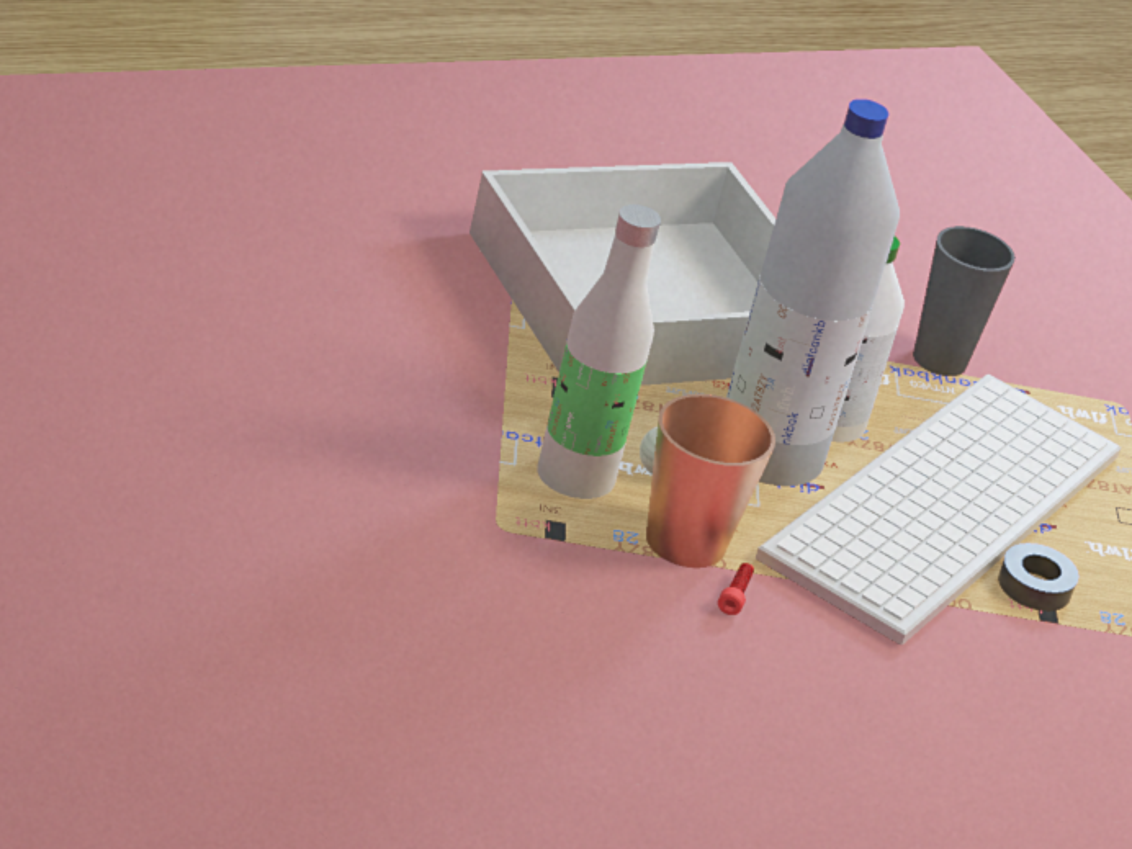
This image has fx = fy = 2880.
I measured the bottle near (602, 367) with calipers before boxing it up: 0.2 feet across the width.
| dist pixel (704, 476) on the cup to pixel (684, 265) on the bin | 1.5 feet |
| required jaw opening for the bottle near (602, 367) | 0.2 feet |
